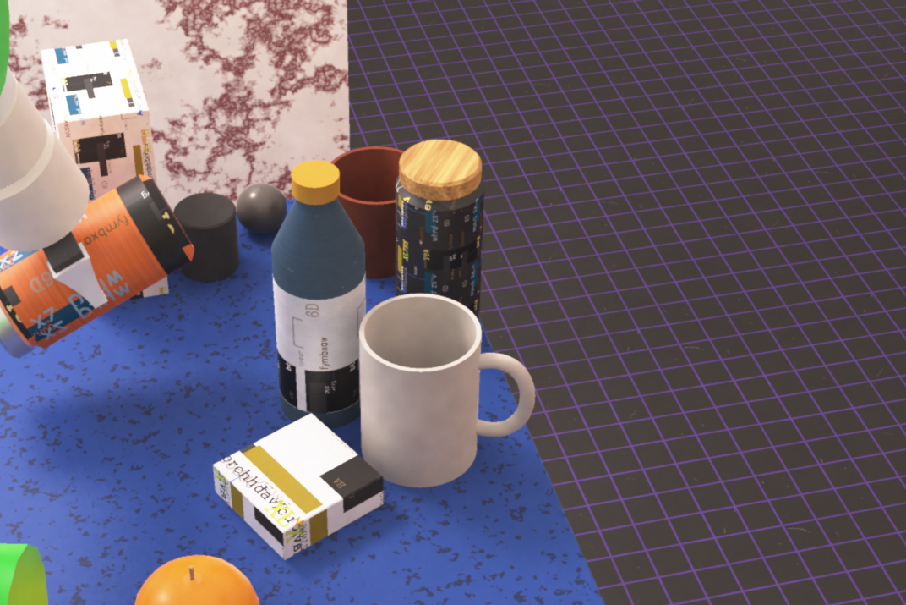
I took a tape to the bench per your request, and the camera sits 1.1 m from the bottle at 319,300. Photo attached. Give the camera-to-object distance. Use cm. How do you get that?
Distance ≈ 110.0 cm, as given
There's nothing to calculate: the depth is 110.0 cm.
